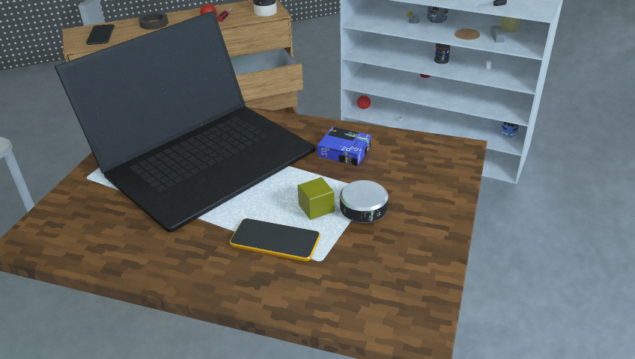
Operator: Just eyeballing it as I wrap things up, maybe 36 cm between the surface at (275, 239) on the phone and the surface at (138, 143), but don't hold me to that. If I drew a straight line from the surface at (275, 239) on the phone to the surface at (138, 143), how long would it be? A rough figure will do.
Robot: That's roughly 39 cm.
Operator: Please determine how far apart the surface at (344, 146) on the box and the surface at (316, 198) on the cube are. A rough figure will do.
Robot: Roughly 19 cm in a straight line.
